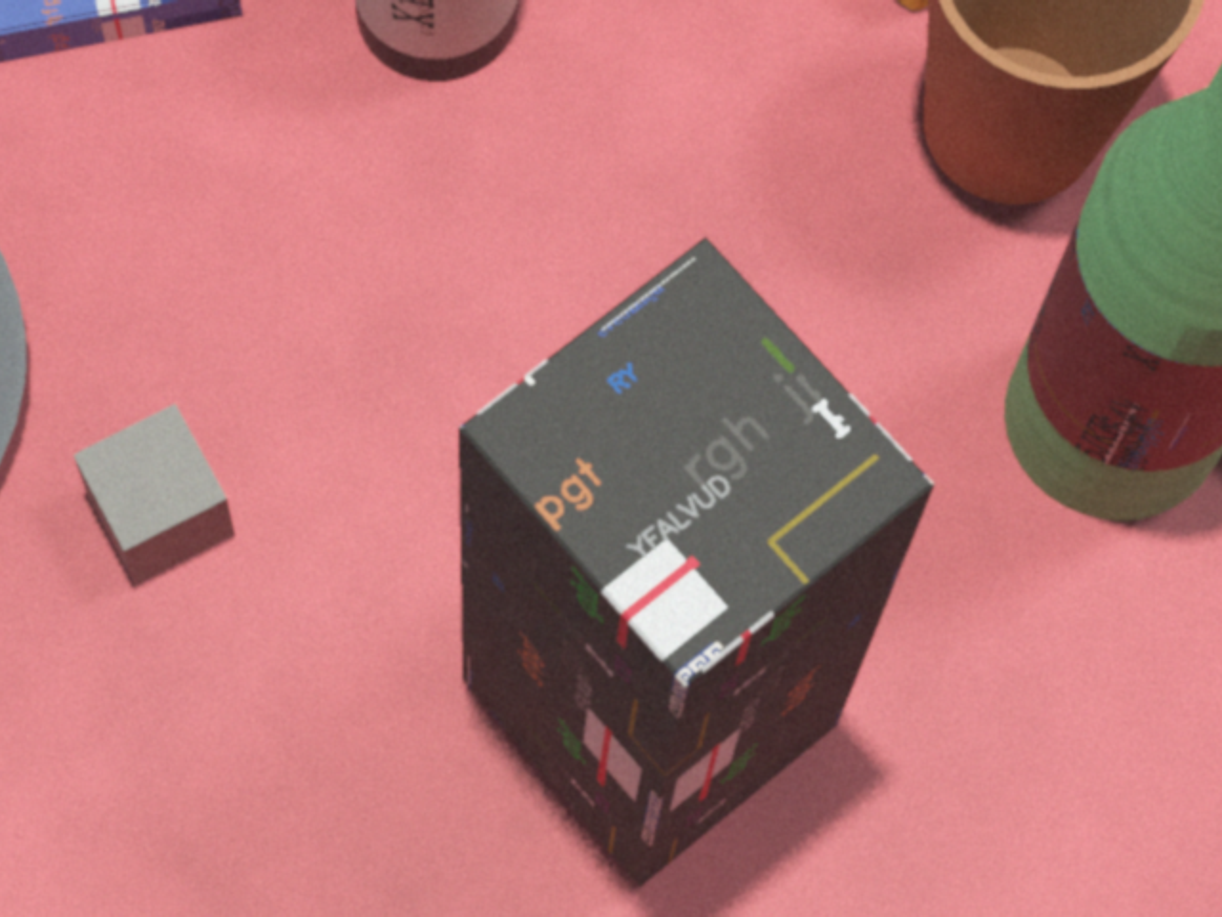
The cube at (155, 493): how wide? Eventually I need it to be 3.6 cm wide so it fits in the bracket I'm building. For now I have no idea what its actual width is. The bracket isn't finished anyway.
3.1 cm.
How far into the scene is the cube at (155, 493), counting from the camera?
84.9 cm.
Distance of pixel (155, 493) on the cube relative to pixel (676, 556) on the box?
21.9 cm.
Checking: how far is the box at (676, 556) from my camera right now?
66.9 cm.
